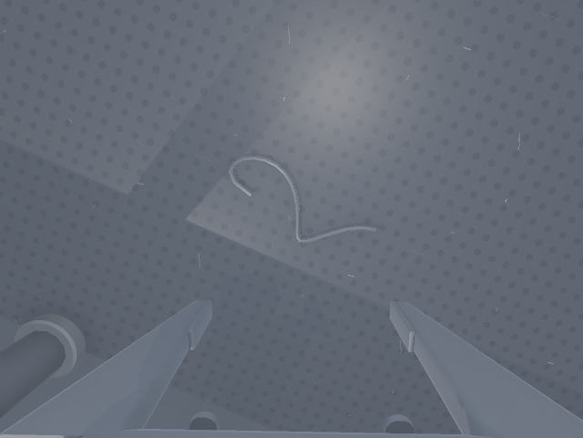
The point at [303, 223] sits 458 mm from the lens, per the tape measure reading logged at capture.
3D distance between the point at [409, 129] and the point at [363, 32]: 144 mm
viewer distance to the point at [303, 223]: 458 mm
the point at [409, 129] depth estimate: 426 mm
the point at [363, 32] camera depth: 405 mm
